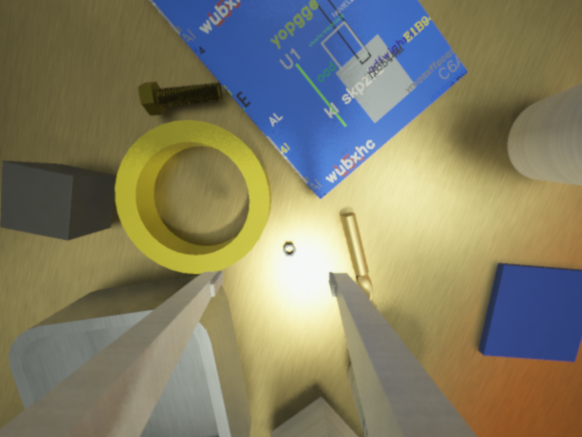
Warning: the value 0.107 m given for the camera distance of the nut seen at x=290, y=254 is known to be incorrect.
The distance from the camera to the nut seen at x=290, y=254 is 0.2 m.
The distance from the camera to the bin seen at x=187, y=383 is 0.217 m.
